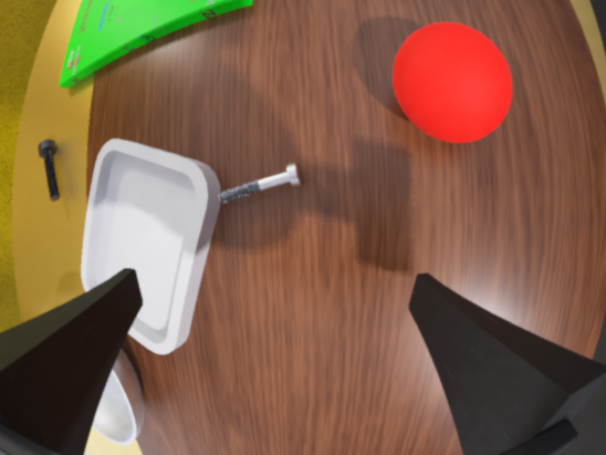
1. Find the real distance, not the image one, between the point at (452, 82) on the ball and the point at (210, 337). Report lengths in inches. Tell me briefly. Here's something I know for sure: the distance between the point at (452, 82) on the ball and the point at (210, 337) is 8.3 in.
Straight line: 8.3 in.
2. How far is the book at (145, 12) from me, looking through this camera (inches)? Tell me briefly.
7 in.
